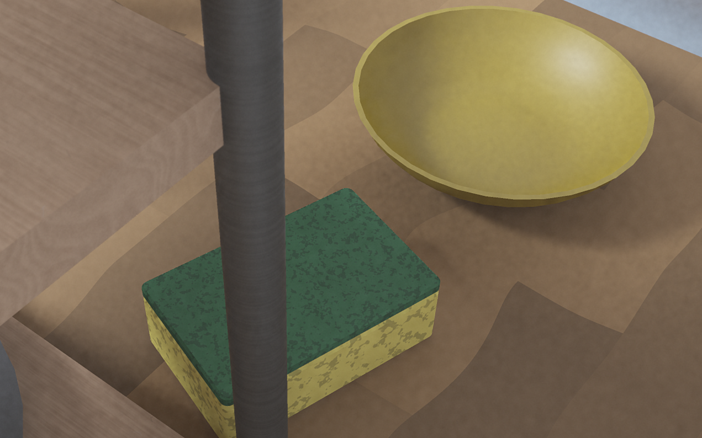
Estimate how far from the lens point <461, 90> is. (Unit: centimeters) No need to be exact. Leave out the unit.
57
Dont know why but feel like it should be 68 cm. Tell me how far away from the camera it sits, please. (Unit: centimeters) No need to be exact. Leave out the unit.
57
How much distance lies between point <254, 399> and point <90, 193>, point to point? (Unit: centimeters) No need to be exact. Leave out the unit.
13
